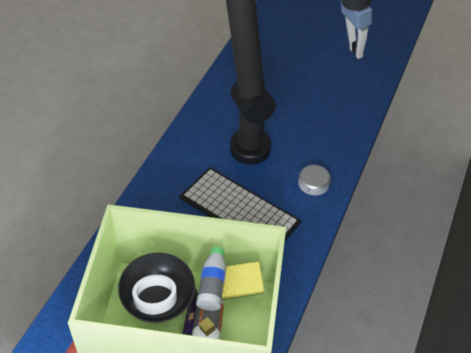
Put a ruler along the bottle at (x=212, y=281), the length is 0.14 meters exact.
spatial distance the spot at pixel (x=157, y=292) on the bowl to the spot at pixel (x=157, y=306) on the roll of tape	0.08 meters
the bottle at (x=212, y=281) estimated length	0.14 meters
